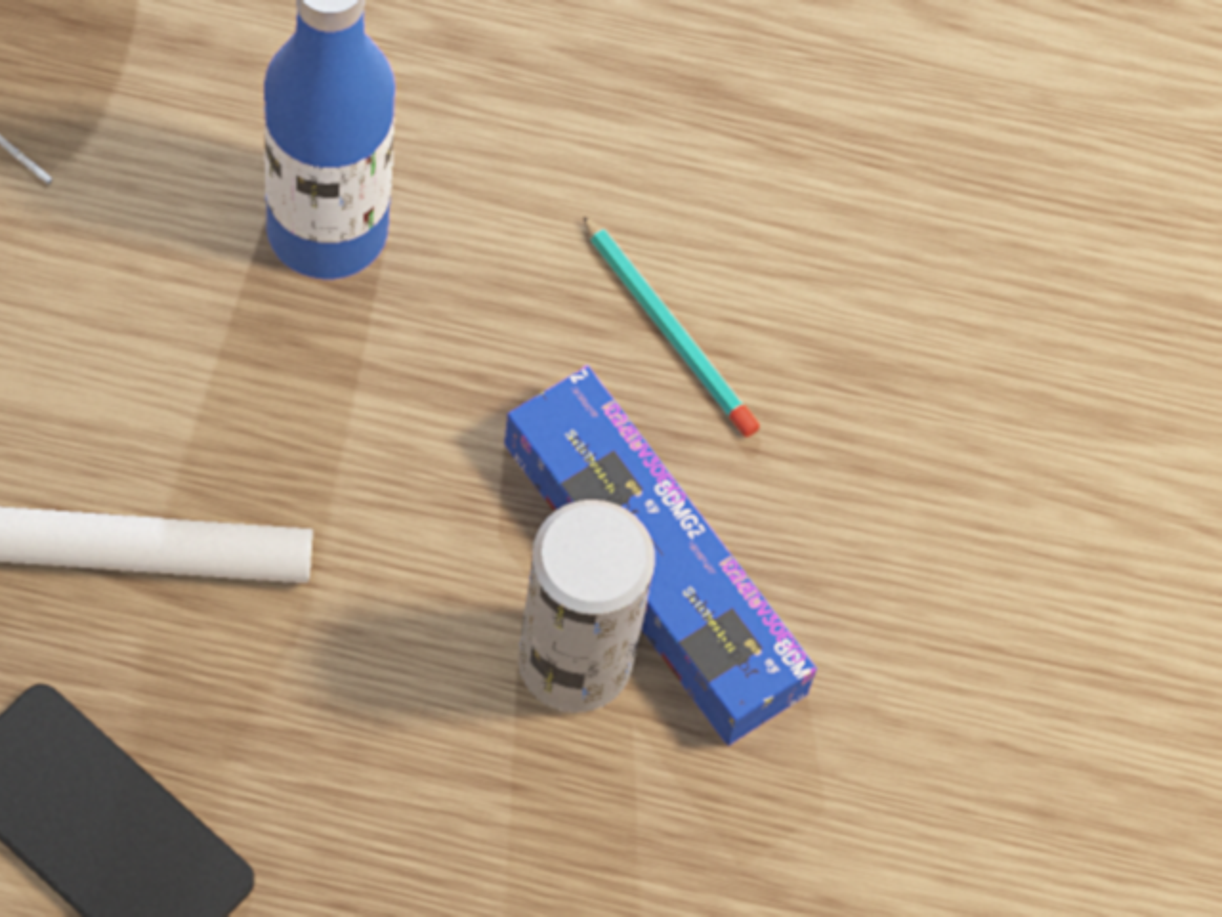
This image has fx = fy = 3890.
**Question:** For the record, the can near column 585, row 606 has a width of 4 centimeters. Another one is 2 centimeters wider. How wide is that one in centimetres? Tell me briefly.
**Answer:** It works out to 6 centimeters.

